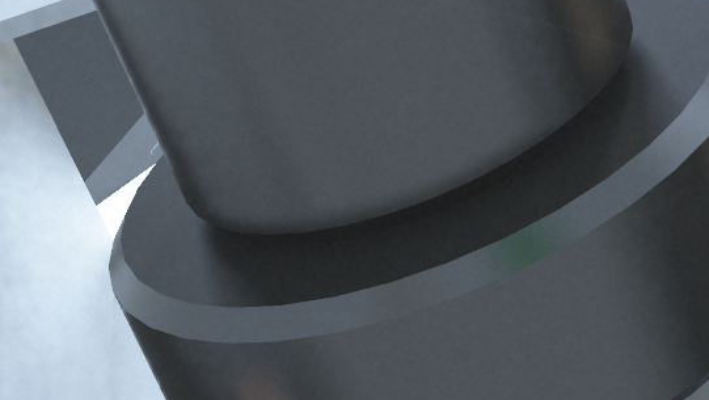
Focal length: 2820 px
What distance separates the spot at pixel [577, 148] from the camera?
The spot at pixel [577, 148] sits about 0.284 m away.
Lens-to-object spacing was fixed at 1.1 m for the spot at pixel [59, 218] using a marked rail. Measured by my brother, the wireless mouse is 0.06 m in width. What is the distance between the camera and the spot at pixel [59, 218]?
1.1 m.
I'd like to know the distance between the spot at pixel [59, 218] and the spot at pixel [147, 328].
It comes to 0.807 m.
